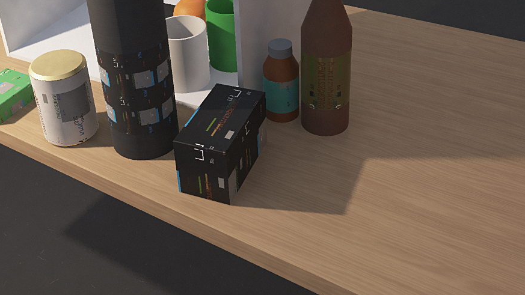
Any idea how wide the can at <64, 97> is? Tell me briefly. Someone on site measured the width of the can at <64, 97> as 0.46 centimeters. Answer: 0.46 centimeters can't be right. It looks like about 7.1 centimeters.
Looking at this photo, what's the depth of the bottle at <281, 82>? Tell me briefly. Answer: 85.1 centimeters from the camera.
